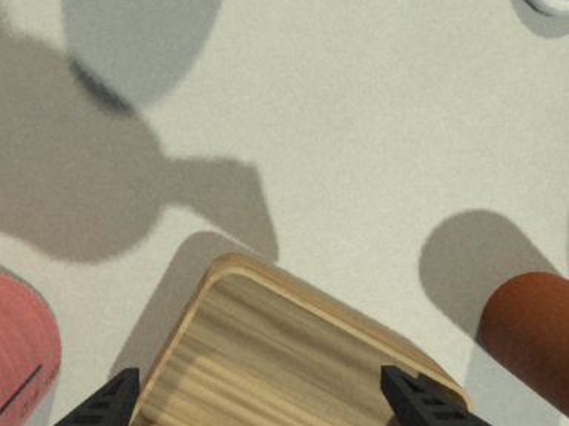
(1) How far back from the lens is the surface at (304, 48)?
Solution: 8.5 inches
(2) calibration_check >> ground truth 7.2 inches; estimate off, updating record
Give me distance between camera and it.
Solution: 7.2 inches
